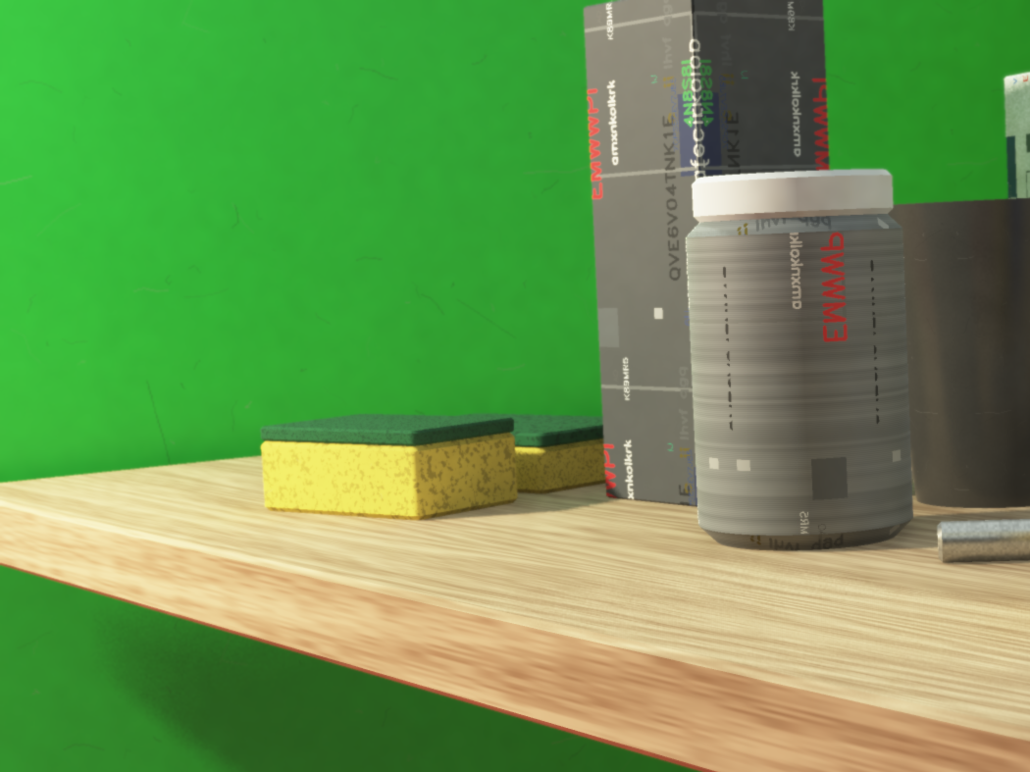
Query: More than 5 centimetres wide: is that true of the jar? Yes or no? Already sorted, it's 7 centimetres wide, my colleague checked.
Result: yes
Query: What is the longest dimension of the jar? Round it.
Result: 12 centimetres
